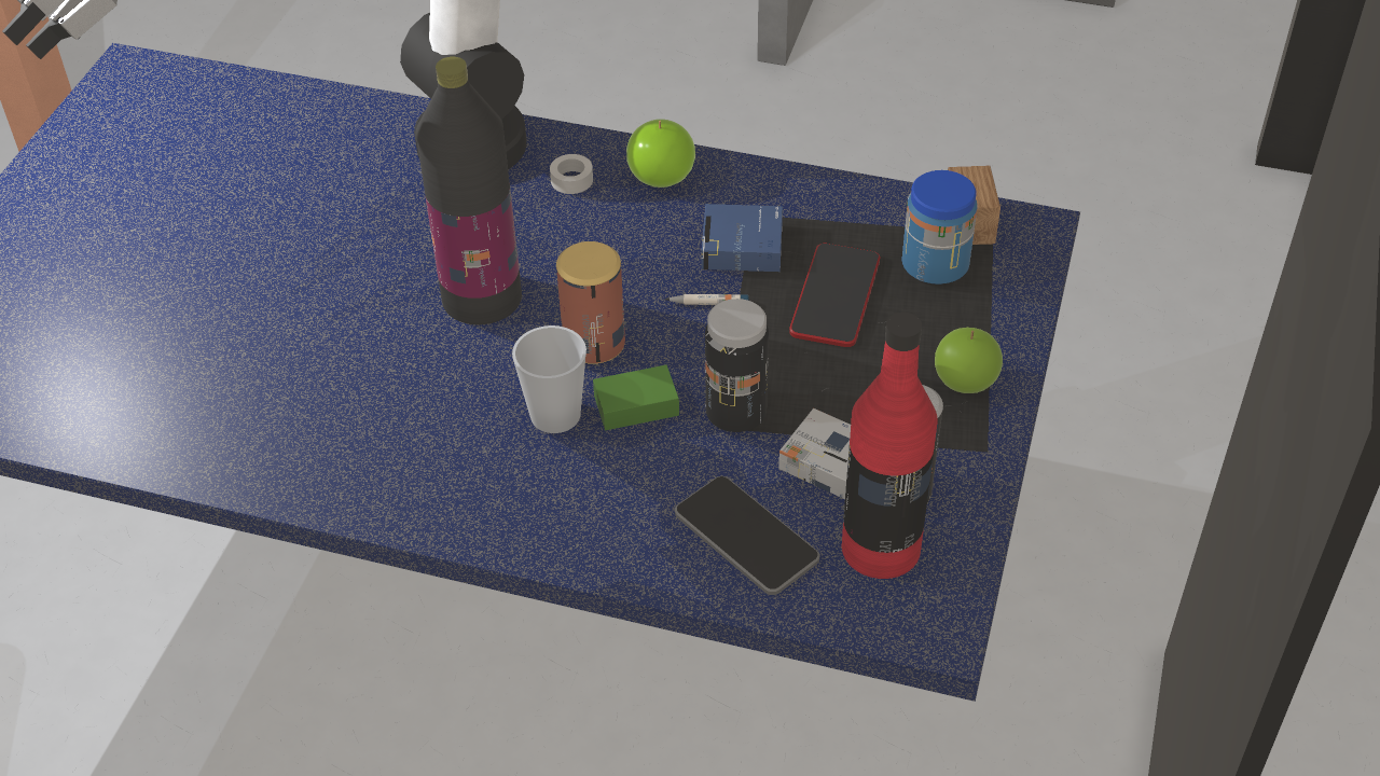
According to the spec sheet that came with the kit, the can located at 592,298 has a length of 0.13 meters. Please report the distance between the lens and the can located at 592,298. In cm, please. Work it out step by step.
Real size = 13.0 cm (as stated)
Endpoints: (586, 241), (596, 364)
Size in the image = sqrt((596 - 586)^2 + (364 - 241)^2) = 123 px
Focal length ≈ 1800 px
Distance from the camera = focal length * real size / size in the image = 1800 * 13.0 / 123 = 190.2 cm
